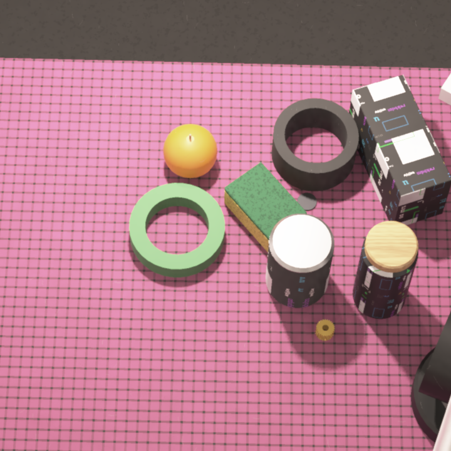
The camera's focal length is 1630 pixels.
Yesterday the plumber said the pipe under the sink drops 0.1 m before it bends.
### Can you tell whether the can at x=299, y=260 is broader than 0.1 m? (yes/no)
no

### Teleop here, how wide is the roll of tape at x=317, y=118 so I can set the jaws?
Approximately 0.1 m.

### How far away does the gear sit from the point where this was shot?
Close to 1.9 m.

